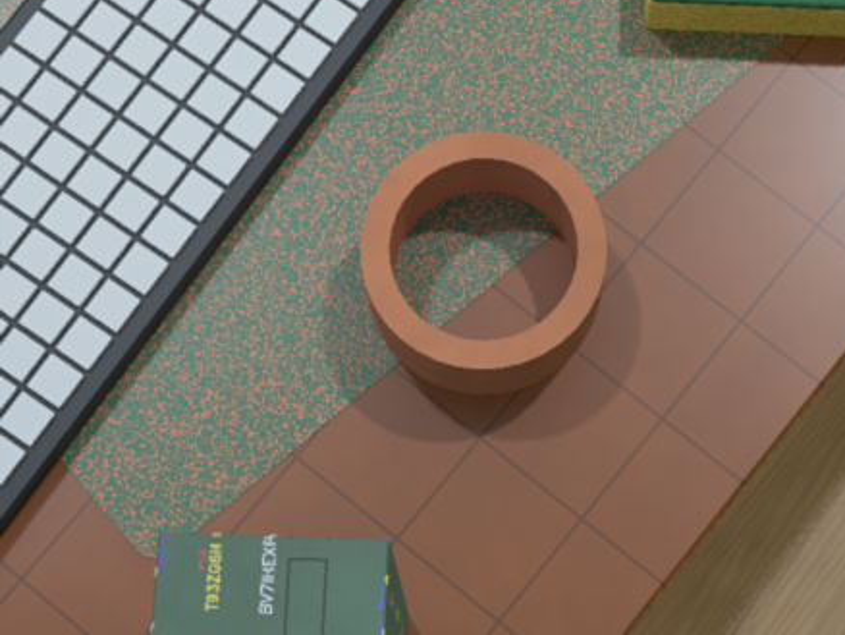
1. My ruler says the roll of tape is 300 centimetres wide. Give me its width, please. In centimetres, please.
That 300 centimetres doesn't fit this picture. I'd estimate 9.7 centimetres.
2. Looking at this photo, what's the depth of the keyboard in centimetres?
108.8 centimetres.
